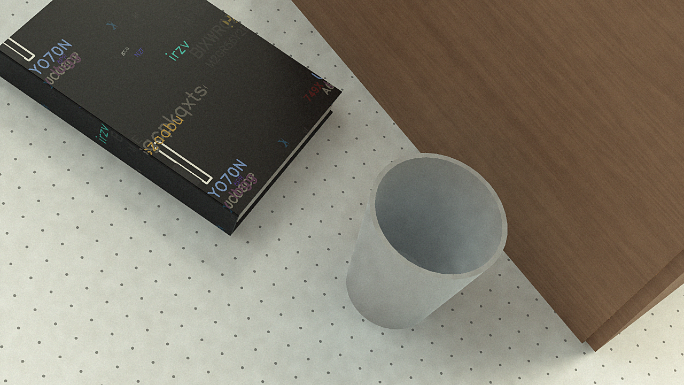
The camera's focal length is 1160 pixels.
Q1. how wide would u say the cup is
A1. 74 mm

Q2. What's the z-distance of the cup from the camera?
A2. 692 mm

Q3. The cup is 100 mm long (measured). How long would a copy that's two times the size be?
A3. 200 mm

